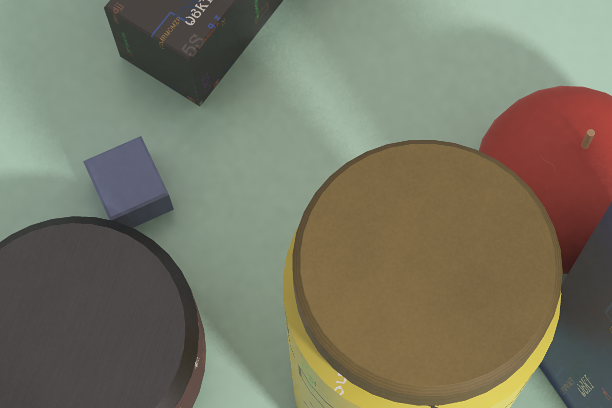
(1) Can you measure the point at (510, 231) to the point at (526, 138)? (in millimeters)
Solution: 110 millimeters
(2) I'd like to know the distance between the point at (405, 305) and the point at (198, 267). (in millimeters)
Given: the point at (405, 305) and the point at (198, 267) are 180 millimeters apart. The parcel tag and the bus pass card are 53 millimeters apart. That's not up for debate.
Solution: 180 millimeters
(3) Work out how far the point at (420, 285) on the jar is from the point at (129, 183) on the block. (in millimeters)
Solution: 188 millimeters
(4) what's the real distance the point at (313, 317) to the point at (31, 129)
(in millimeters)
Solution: 229 millimeters
